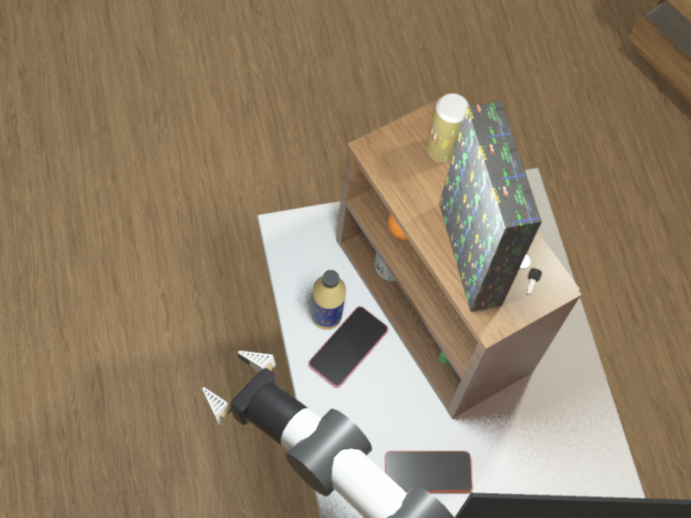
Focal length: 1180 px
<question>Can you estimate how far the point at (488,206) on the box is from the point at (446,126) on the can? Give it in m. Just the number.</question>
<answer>0.26</answer>
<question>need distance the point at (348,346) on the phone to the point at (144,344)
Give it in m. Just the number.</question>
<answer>0.92</answer>
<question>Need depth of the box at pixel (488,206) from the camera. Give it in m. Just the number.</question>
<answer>1.62</answer>
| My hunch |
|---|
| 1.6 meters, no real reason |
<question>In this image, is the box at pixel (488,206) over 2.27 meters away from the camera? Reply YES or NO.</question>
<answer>NO.</answer>
